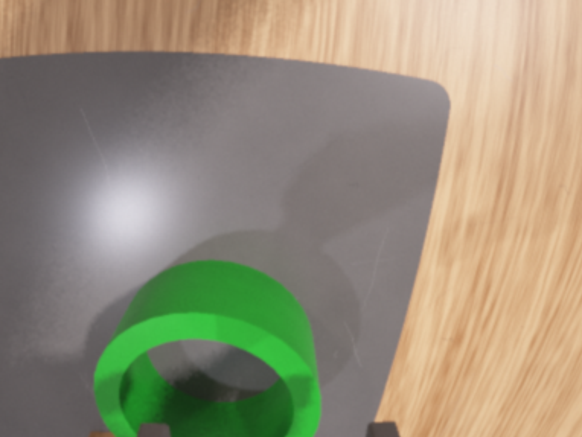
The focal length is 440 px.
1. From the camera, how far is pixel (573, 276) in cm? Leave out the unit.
21.3
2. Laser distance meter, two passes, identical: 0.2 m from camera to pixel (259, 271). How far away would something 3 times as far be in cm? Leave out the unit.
60
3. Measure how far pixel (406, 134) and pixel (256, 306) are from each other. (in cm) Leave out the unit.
9.5
